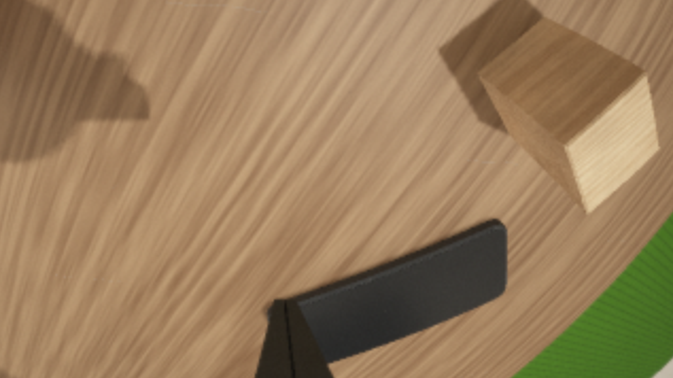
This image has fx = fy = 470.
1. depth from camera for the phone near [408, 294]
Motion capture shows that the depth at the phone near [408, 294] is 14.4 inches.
14.4 inches
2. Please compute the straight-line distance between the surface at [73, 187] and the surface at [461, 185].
about 10.2 inches
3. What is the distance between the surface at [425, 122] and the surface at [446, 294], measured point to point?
about 6.3 inches
